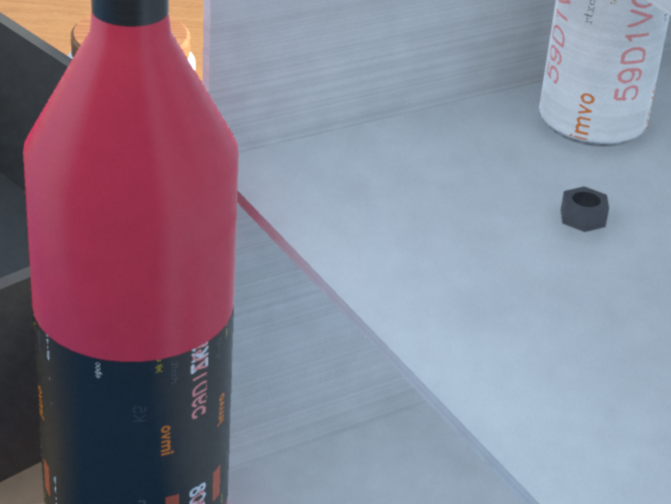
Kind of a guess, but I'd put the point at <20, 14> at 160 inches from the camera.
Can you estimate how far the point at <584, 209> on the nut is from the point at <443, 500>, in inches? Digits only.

8.3

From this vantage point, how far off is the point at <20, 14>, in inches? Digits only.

125.3

